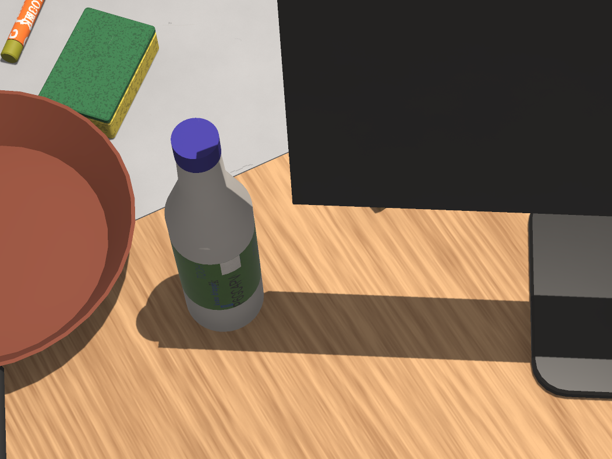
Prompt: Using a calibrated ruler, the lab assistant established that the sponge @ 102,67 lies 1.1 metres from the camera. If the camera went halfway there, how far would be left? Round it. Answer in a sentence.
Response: Going by the figure you gave, it's 0.55 metres.

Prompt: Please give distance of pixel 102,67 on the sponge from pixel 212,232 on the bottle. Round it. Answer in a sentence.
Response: I get 0.27 metres.

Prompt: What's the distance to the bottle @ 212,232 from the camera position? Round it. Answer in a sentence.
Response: The camera is 0.89 metres from the bottle @ 212,232.

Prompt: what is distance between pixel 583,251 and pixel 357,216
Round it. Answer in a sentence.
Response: It comes to 0.18 metres.

